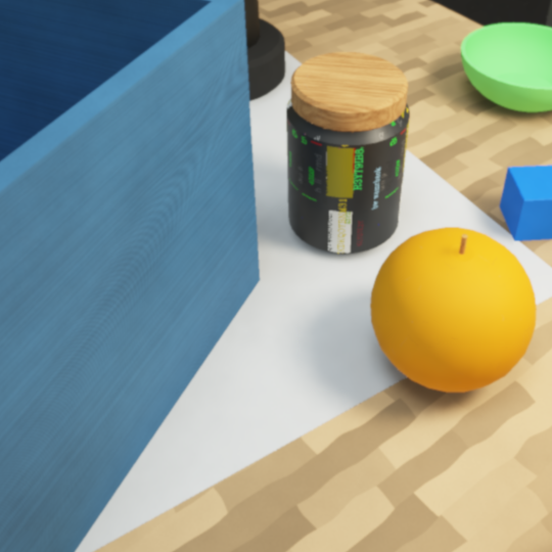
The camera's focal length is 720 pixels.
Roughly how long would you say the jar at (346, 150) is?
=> 114 millimetres
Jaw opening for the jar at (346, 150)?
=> 64 millimetres
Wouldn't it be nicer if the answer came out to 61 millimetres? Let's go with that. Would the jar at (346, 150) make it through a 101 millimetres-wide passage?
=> yes
